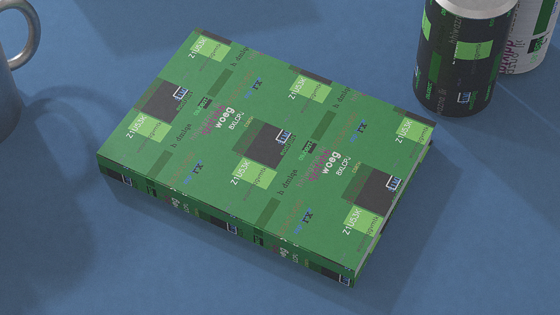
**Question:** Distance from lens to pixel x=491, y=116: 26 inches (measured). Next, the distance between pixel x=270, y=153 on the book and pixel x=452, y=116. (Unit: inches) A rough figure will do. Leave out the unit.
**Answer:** 5

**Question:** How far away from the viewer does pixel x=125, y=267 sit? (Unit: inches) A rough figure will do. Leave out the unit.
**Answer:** 23

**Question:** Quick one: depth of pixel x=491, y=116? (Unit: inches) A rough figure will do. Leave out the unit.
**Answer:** 26

